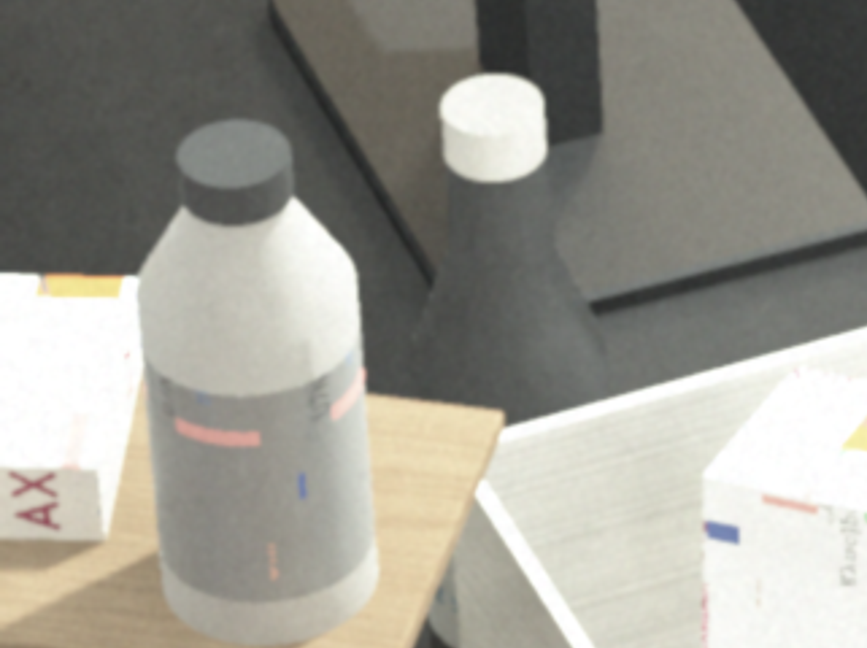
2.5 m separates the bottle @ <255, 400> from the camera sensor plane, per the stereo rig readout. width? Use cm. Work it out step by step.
Depth ≈ 250.0 cm (as stated)
Edge pixels: (145, 391), (361, 374)
Span in pixels = √((361 - 145)² + (391 - 374)²) = 217 px
Focal length ≈ 9370 px
Real span = depth × span in pixels / focal length = 250.0 × 217 / 9370 = 5.8 cm
